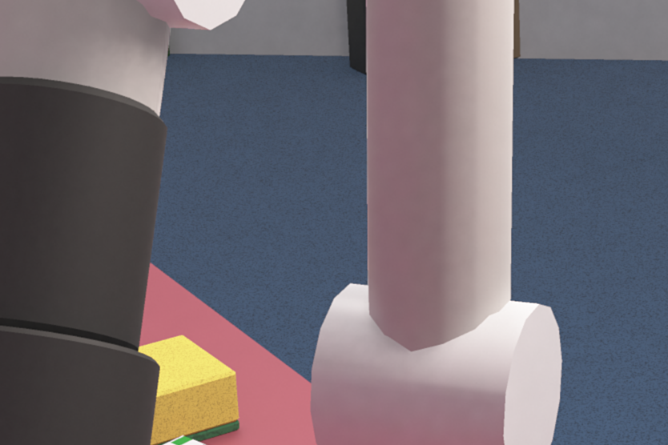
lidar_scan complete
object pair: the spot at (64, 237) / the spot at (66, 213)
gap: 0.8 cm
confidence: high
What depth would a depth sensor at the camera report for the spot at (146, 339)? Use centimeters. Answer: 169 cm
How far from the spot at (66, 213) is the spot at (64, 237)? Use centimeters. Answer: 0.8 cm
